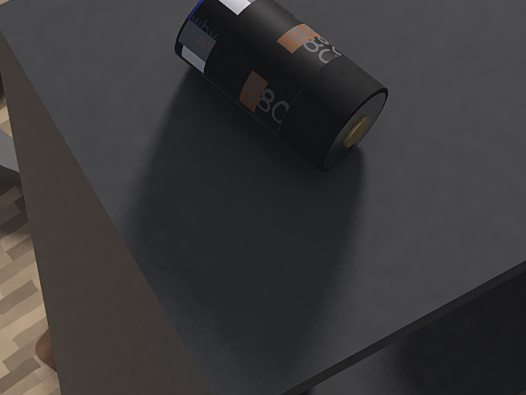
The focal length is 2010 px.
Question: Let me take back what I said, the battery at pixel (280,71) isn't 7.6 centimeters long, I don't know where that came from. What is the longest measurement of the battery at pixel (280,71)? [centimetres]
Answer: That's around 6.6 centimeters.

